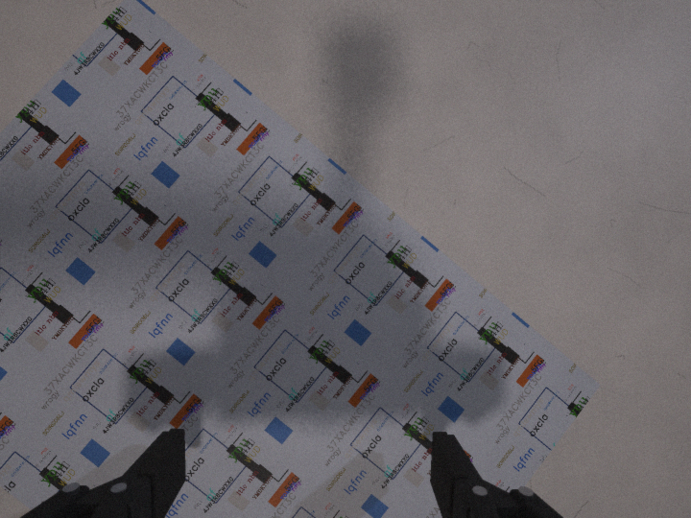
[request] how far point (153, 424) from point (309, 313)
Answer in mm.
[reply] 88 mm
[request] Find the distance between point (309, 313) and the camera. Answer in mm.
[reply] 195 mm
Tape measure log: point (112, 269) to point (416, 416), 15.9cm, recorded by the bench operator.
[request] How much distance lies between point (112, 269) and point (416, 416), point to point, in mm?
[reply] 159 mm
